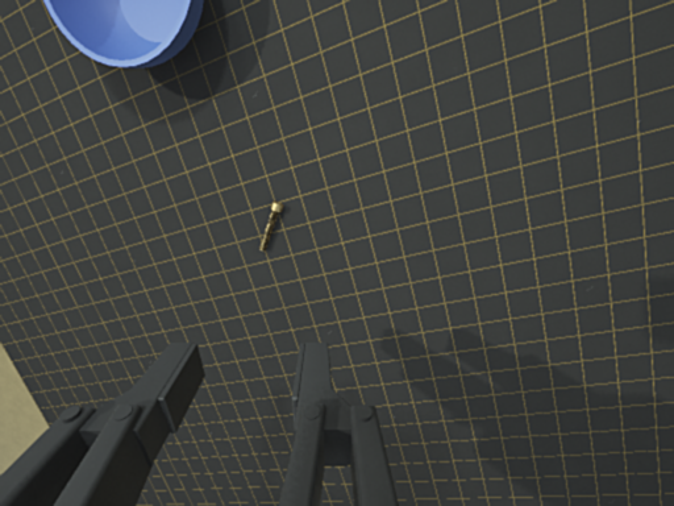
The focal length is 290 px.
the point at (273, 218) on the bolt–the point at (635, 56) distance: 215 millimetres
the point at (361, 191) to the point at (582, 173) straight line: 125 millimetres
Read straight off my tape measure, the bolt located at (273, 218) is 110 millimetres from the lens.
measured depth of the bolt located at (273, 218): 110 millimetres
